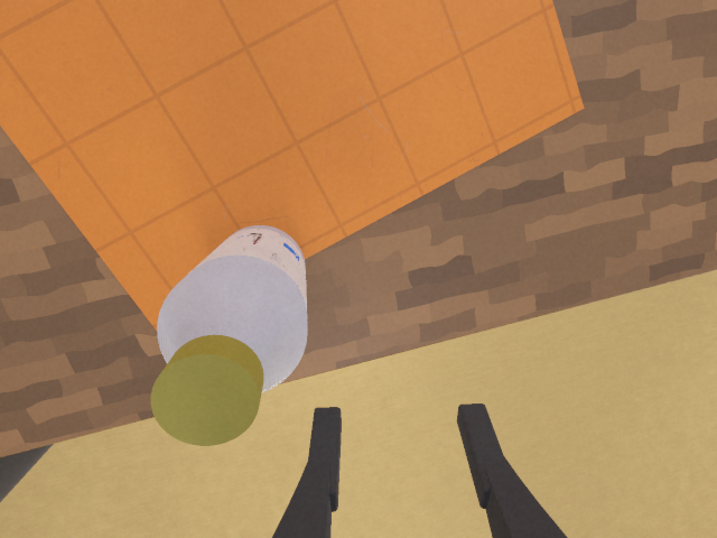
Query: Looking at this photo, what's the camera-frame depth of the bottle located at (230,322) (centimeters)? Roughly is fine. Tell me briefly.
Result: Roughly 13 cm from the viewpoint.
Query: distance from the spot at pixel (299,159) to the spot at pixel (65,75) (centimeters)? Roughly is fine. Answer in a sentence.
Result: They're about 14 cm apart.
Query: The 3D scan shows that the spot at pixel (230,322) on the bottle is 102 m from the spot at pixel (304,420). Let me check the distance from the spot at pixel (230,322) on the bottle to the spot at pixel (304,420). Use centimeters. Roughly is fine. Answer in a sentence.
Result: That 102 m doesn't fit this picture. I'd estimate 102 cm.
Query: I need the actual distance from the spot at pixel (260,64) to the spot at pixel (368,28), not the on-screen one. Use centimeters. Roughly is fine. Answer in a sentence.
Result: My estimate is 7 cm.
